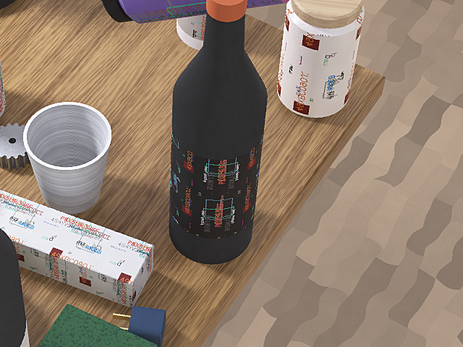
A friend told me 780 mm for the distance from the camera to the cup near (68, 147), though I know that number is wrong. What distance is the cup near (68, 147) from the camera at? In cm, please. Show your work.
Actual span ≈ 7.2 cm
Edges: (25, 148), (105, 164)
Apparent span = √((105 - 25)² + (164 - 148)²) = 82 px
Focal length ≈ 1320 px
Depth = focal length · actual span / apparent span = 1320 · 7.2 / 82 = 115.9 cm
